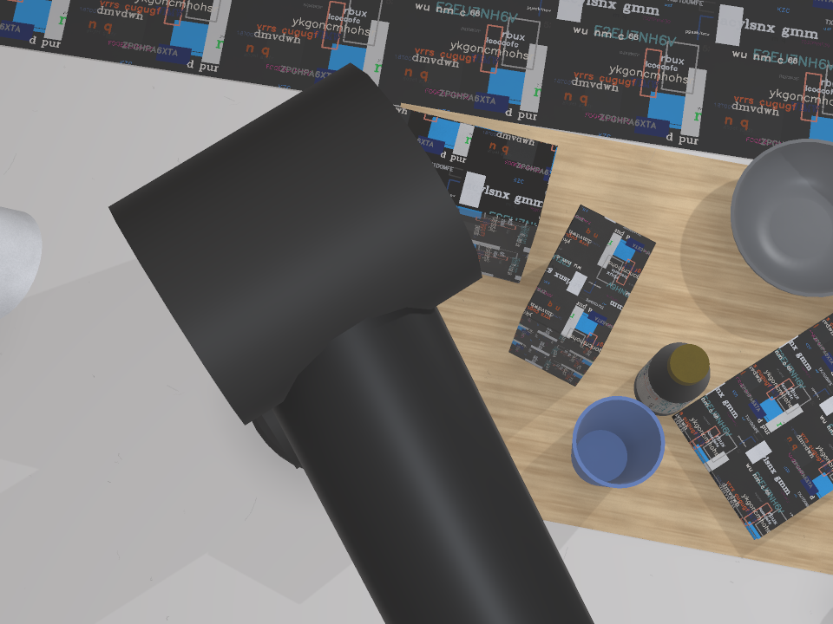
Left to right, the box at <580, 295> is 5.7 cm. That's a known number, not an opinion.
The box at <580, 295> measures 5.7 cm across.
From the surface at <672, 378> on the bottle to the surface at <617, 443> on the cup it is 11.1 cm.
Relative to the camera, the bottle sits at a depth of 100.1 cm.
